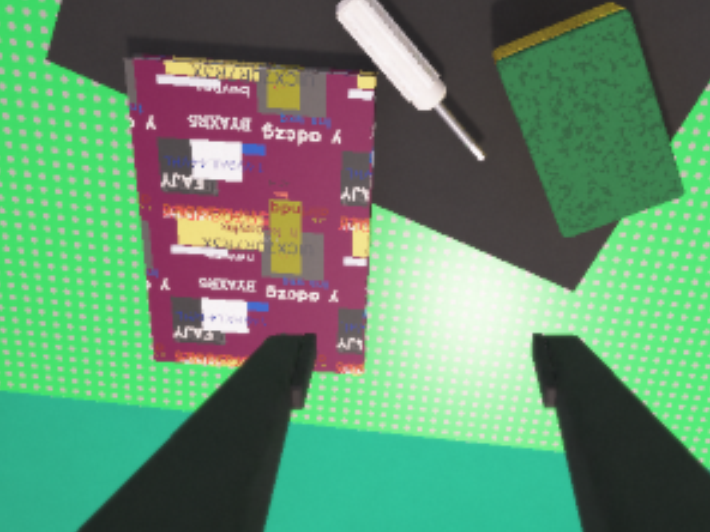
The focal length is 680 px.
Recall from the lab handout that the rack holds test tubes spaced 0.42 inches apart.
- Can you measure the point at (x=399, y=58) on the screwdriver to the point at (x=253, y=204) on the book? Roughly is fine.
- Approximately 5 inches.
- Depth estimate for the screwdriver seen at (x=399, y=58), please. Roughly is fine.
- Roughly 14 inches.
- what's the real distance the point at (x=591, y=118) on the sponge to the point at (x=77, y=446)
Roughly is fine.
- Around 56 inches, point to point.
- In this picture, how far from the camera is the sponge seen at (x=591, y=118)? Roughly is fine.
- About 13 inches from the camera.
